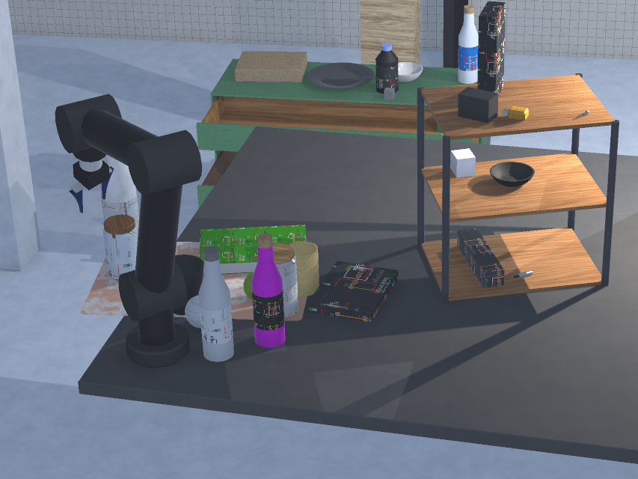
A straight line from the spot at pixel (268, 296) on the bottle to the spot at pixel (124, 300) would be 28 centimetres long.
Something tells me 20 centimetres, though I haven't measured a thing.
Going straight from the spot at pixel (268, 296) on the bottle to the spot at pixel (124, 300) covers 28 centimetres.
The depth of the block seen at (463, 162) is 323 centimetres.
